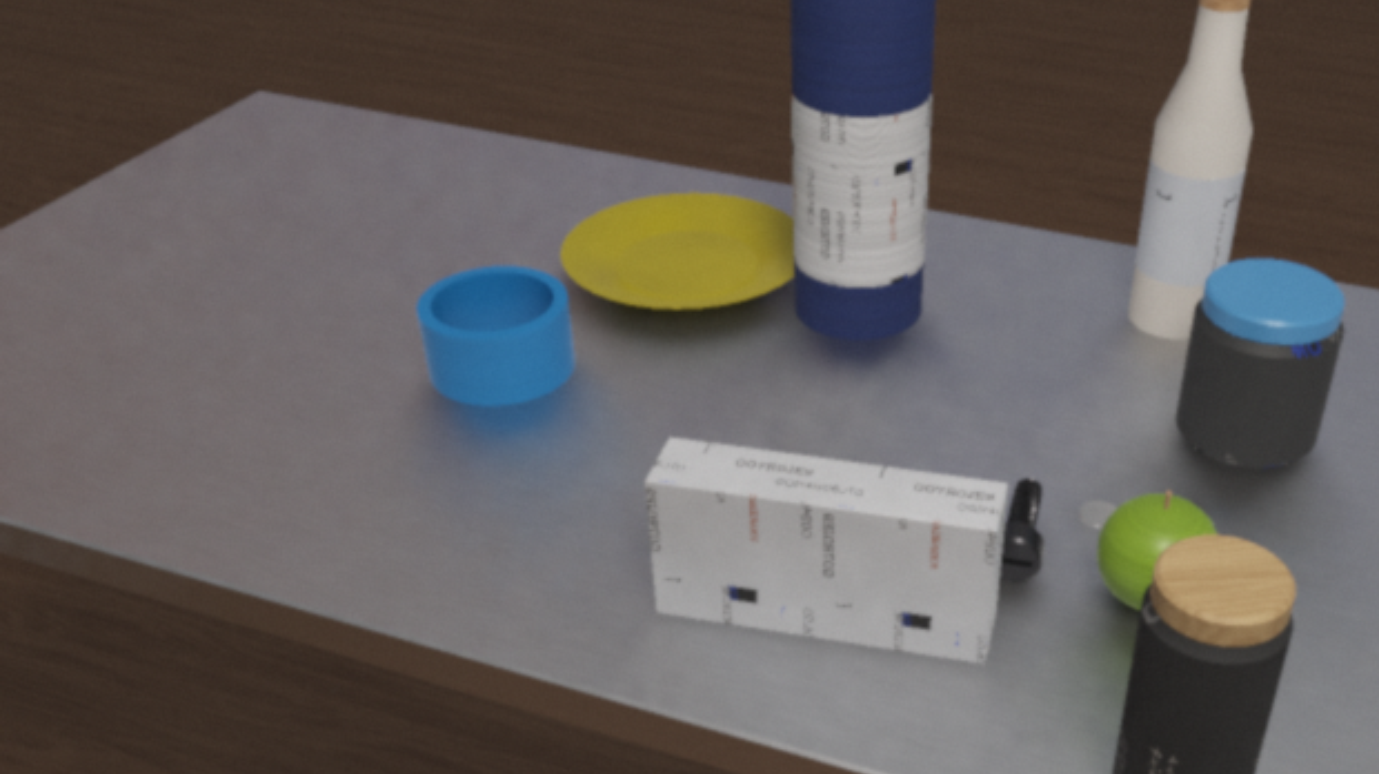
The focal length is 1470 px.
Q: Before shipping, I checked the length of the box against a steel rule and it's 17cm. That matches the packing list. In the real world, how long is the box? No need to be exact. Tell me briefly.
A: 17cm end to end.
